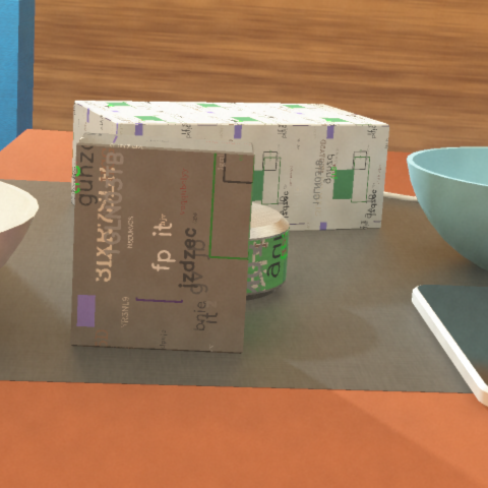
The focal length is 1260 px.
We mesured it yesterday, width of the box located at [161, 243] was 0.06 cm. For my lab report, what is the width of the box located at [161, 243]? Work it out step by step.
0.06 cm can't be right, so I'll go by the picture.
Distance from the camera ≈ 50.1 cm
Edge pixels: (73, 238), (248, 247)
Size in pixels = √((248 - 73)² + (247 - 238)²) = 175 px
Physical size = distance from the camera · size in pixels / focal length = 50.1 · 175 / 1260 = 7.0 cm
